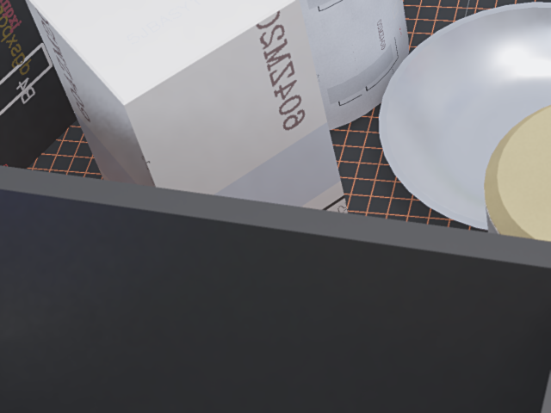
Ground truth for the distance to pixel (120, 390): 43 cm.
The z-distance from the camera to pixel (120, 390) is 43 cm.
